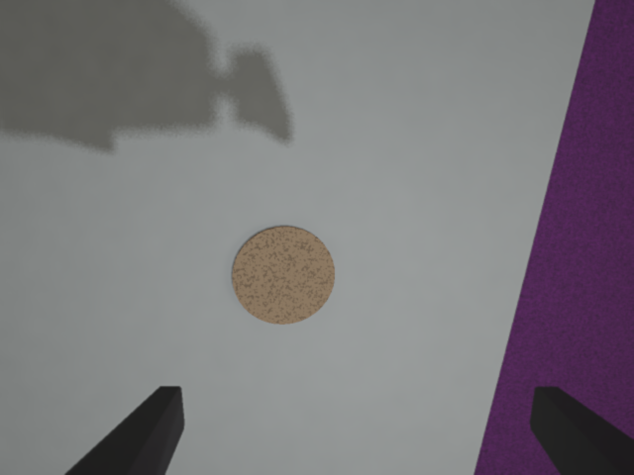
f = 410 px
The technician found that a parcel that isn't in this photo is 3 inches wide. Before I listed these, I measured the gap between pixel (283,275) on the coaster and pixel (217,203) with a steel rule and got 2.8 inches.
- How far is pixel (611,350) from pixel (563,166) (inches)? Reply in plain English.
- It comes to 23.1 inches.
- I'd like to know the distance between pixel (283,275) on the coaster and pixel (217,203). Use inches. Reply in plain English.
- From what you told me, 2.8 inches.
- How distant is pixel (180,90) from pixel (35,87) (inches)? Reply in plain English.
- It comes to 3.4 inches.
